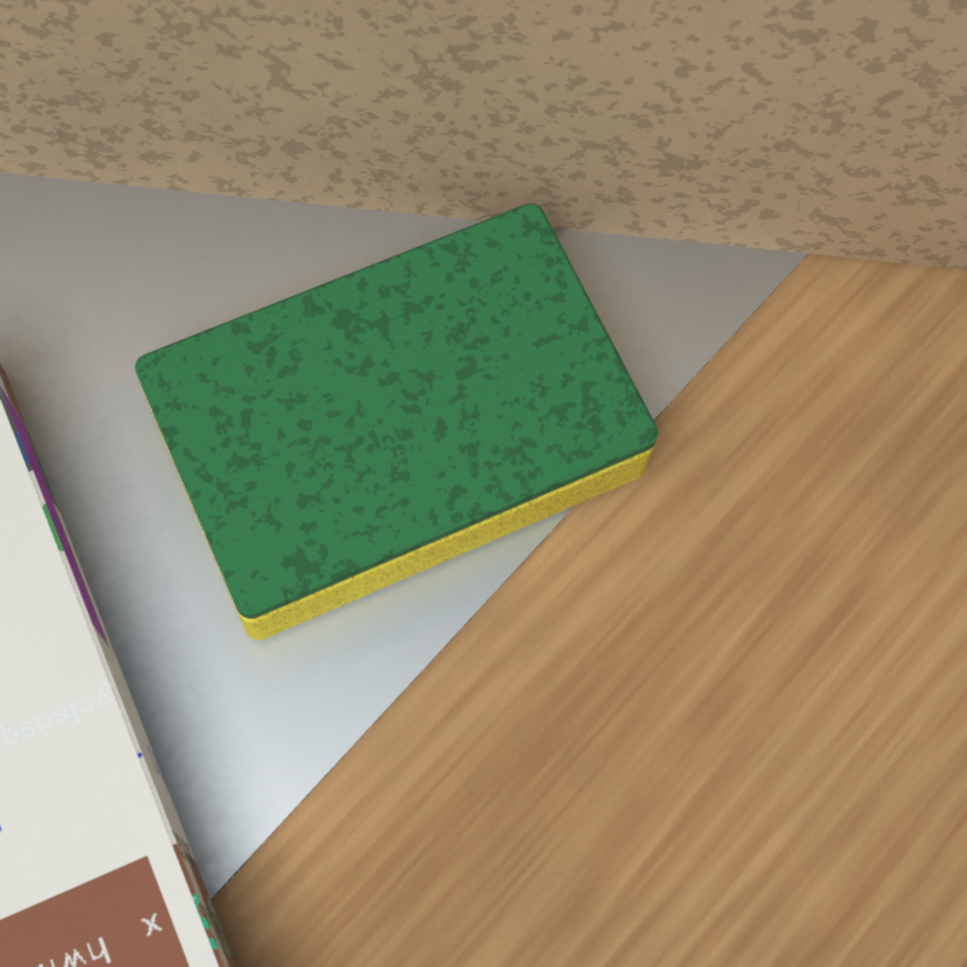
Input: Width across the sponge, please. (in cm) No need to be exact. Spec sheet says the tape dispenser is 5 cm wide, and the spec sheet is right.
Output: Approx. 7 cm.
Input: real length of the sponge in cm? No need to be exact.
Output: Approx. 11 cm.
